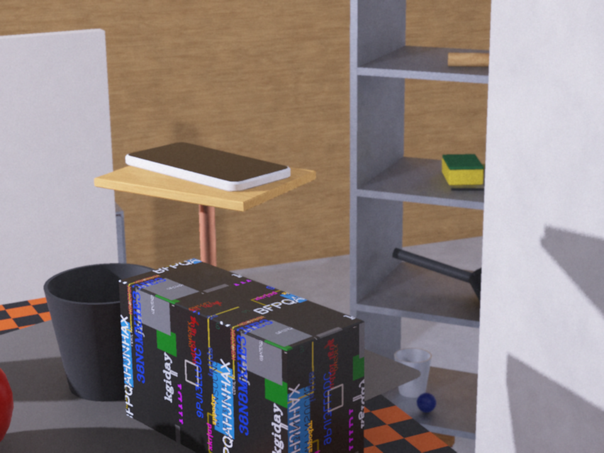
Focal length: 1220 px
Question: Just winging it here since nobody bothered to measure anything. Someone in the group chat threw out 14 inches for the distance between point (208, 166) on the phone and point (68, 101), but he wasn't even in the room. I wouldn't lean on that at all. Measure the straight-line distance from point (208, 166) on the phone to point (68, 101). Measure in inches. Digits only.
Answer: 19

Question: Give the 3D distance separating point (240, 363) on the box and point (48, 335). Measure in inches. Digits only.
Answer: 12.3

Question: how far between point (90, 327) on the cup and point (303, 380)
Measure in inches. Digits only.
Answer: 7.9

